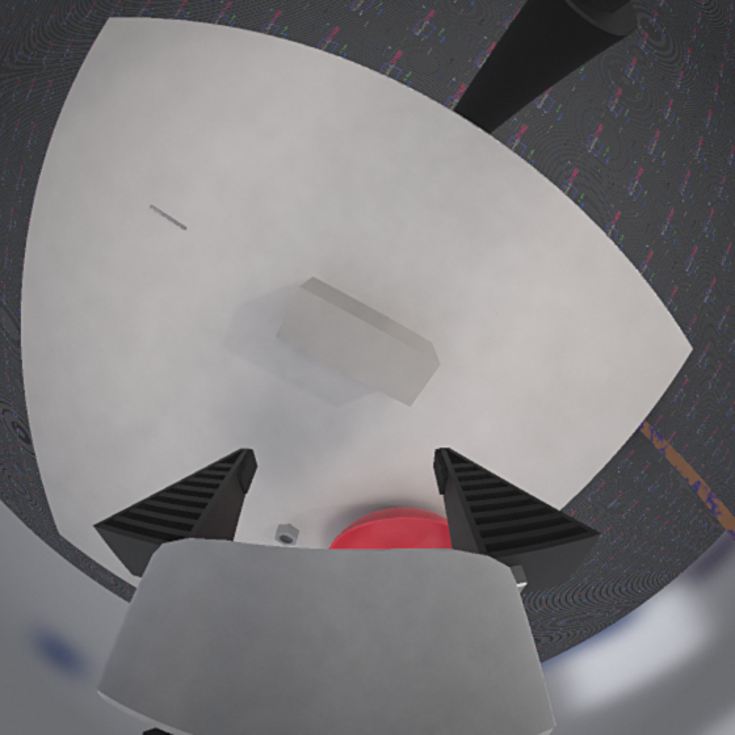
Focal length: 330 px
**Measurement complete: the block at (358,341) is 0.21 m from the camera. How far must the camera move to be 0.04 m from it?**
0.17 m

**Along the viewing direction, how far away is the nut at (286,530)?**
Approx. 0.339 m

